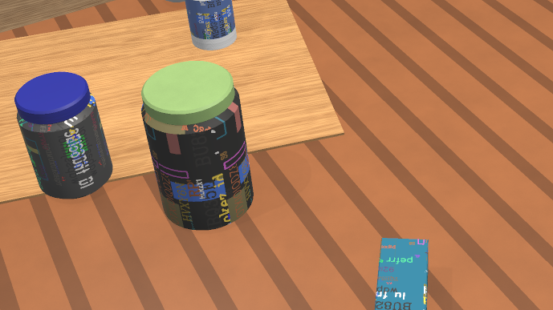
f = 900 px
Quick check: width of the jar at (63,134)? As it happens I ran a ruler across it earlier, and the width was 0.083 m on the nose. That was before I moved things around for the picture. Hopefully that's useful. 0.083 m
